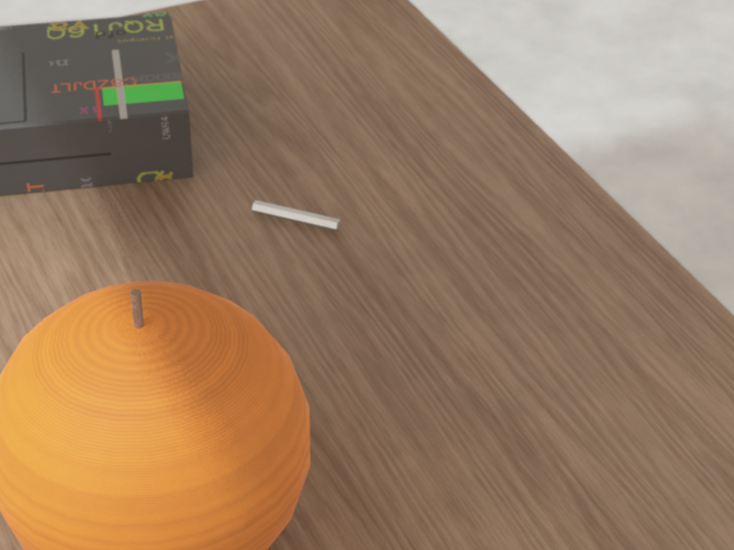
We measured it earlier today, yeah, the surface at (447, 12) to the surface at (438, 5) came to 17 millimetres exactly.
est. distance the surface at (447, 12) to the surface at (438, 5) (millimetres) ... 17
